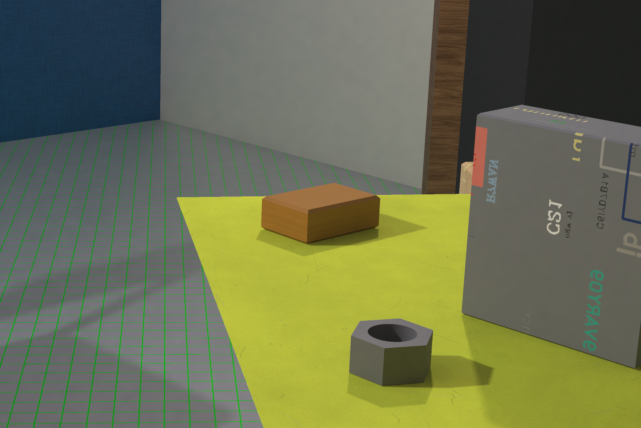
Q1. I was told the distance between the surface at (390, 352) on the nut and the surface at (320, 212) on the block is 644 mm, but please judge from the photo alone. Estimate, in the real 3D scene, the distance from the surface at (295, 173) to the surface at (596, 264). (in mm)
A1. about 3559 mm

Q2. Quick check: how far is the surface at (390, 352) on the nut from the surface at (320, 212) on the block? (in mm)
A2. about 161 mm

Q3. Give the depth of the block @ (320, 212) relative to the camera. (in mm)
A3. about 568 mm

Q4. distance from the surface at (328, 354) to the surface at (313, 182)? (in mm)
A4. about 3449 mm

